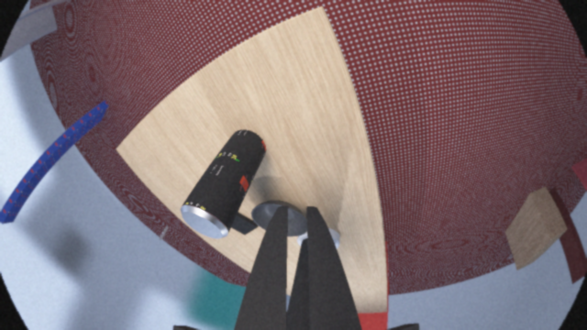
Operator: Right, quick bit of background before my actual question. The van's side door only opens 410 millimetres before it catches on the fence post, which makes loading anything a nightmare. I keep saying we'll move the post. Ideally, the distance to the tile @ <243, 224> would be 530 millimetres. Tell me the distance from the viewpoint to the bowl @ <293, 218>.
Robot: The scene depth at the bowl @ <293, 218> is 357 millimetres.
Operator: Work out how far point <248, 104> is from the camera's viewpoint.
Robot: The camera sees point <248, 104> at a depth of 221 millimetres.
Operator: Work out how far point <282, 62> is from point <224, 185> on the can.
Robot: The segment joining point <224, 185> on the can and point <282, 62> has a length of 136 millimetres.
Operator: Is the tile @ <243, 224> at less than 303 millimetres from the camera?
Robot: no
